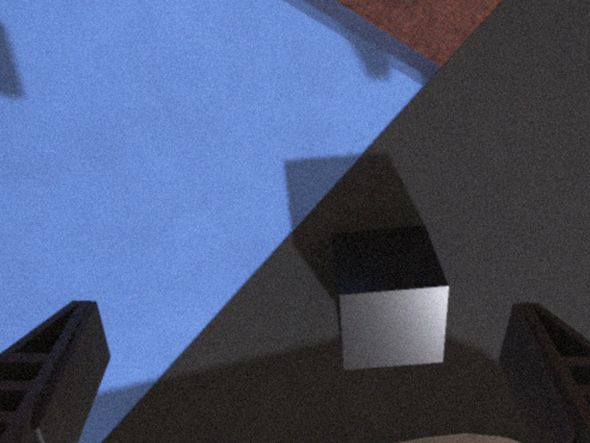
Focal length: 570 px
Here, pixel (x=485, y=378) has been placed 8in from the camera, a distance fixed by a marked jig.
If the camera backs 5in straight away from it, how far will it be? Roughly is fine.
13in
